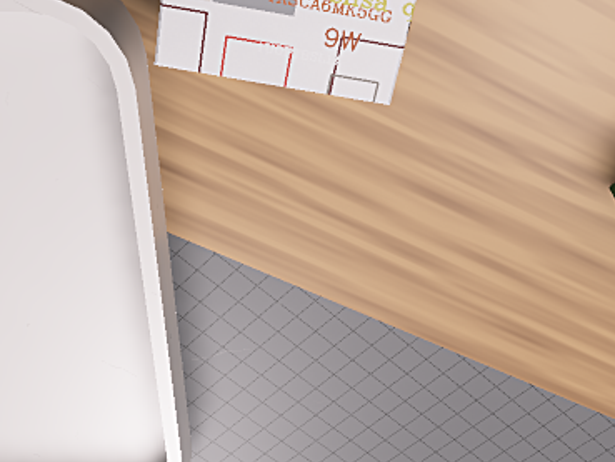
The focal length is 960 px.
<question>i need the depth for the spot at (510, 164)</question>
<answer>0.35 meters</answer>
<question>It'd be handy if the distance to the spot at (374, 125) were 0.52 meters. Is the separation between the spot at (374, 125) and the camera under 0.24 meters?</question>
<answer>No</answer>
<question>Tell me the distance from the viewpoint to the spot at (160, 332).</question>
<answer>0.36 meters</answer>
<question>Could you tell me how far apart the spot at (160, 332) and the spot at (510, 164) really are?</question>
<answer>0.14 meters</answer>
